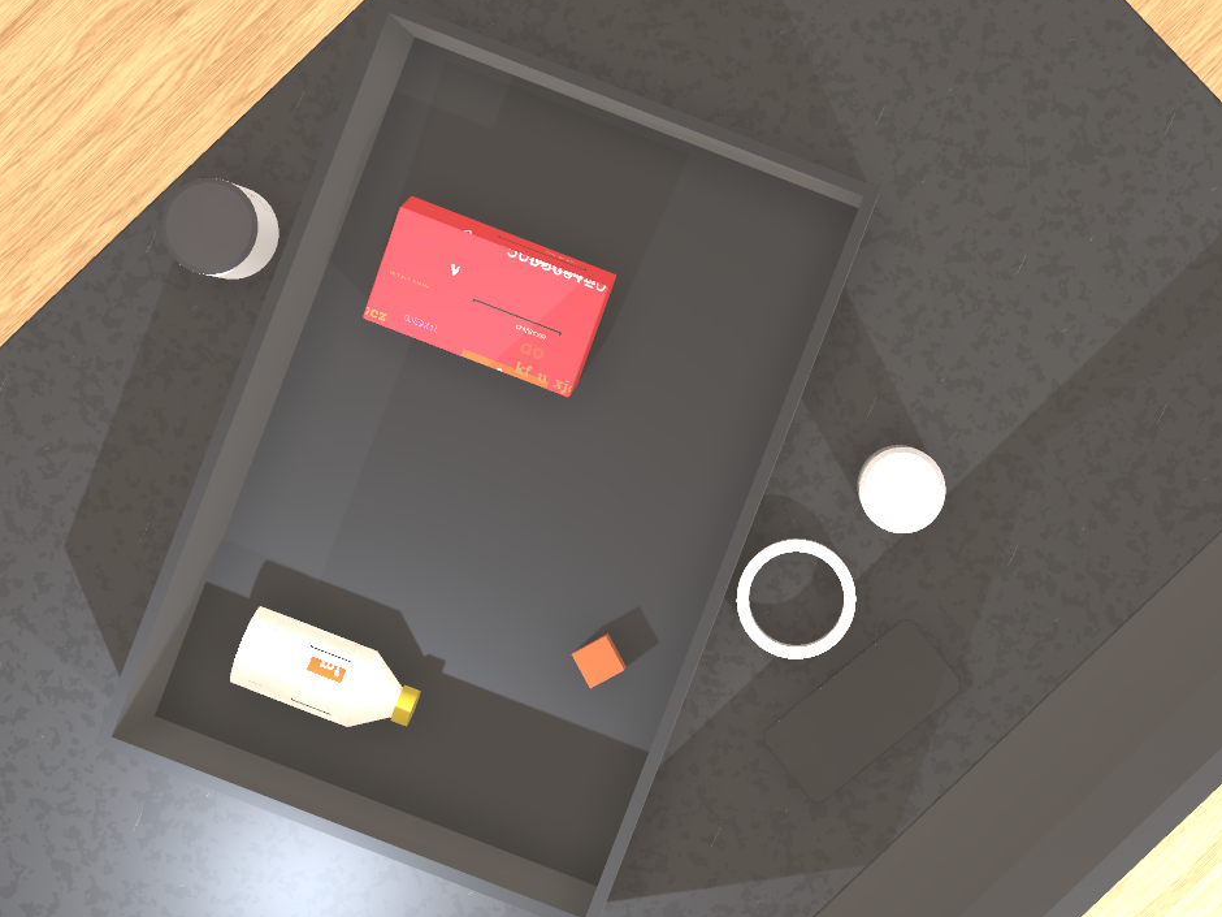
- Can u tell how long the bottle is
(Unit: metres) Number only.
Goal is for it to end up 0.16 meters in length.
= 0.14
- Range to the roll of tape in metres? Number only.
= 2.68
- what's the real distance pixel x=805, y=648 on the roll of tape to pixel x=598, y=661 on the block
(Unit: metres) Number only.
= 0.16
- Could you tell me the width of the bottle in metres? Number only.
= 0.06
